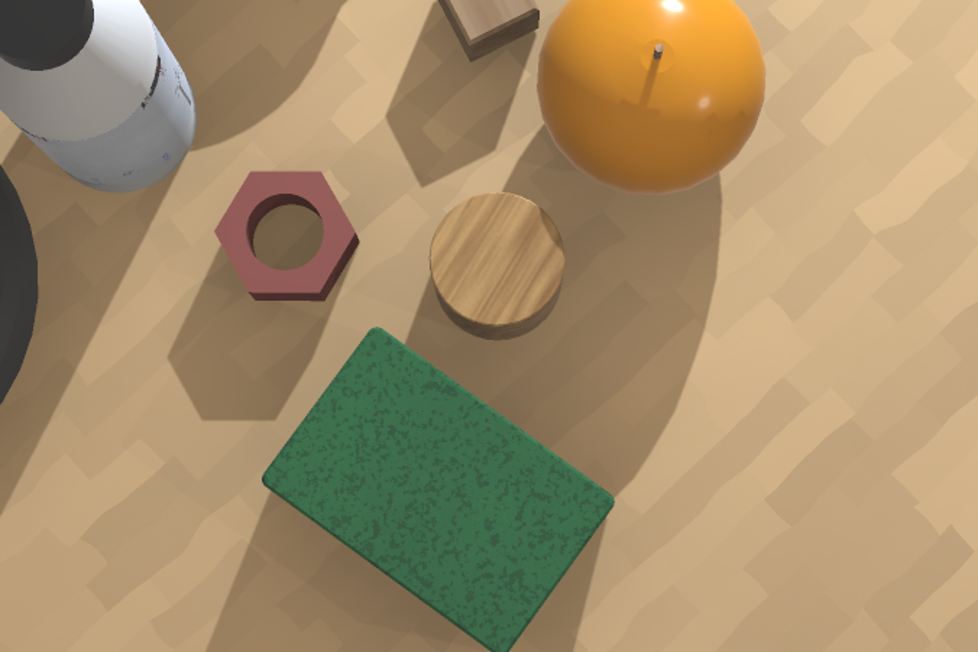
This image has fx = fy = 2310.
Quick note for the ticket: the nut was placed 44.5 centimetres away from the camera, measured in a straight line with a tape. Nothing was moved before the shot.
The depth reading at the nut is 44.5 centimetres.
